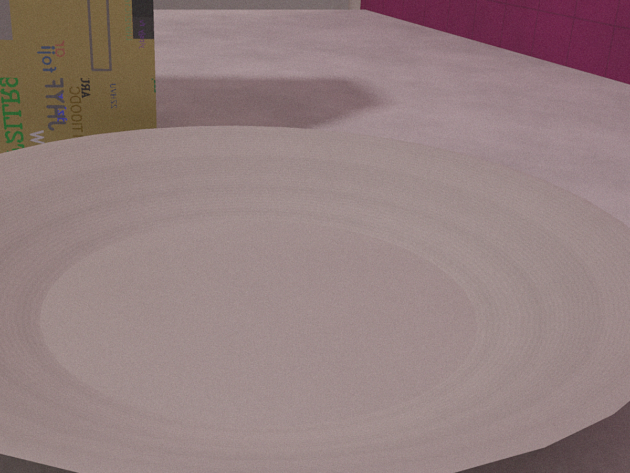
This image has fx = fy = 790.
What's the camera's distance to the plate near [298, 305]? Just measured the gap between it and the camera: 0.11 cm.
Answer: 0.11 cm can't be right. It looks like about 19.8 cm.
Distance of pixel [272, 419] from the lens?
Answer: 15.3 cm
